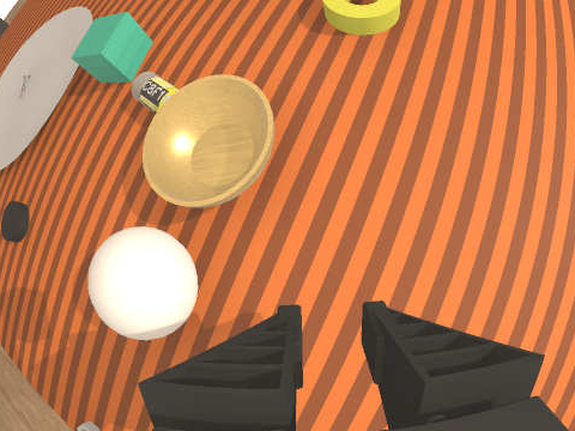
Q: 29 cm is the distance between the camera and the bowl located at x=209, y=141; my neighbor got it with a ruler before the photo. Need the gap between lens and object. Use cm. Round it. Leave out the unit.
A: 29
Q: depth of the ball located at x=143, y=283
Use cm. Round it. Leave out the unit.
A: 19
